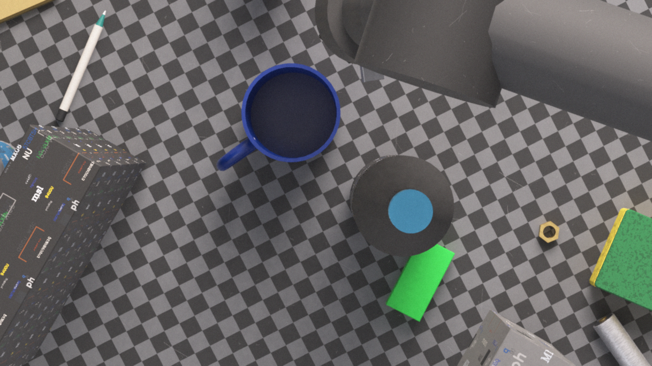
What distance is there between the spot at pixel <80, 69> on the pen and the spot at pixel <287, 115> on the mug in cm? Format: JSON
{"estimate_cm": 18}

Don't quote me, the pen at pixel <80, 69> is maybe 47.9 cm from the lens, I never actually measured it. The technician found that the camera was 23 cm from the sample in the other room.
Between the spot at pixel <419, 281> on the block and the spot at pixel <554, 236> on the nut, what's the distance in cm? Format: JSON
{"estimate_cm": 12.2}

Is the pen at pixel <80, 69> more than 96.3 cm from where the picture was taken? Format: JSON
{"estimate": true}

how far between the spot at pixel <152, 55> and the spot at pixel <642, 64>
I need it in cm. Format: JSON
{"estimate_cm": 55.5}

